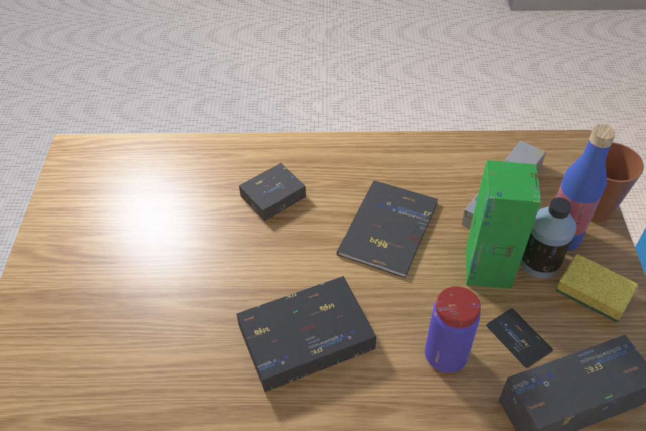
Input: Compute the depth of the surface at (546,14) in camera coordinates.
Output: 2995 mm
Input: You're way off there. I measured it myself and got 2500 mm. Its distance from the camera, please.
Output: 2500 mm
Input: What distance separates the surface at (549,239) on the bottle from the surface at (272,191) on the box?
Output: 375 mm
